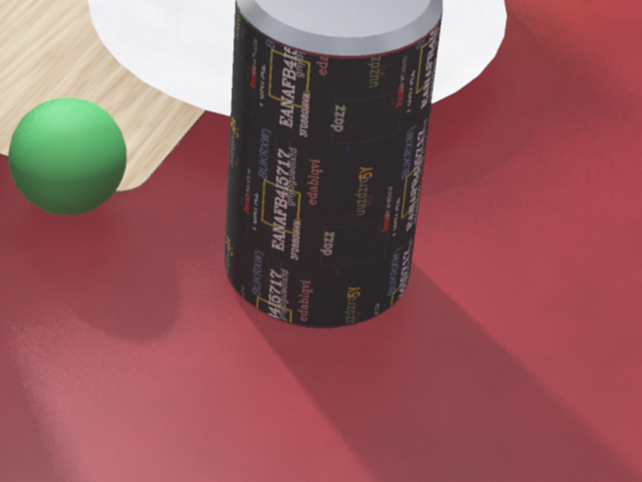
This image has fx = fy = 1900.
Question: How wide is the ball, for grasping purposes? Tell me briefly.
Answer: Close to 4.2 centimeters.

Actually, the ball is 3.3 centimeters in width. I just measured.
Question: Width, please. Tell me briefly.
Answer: From what you told me, 3.3 centimeters.

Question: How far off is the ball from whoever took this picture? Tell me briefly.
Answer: 52.2 centimeters from the camera.

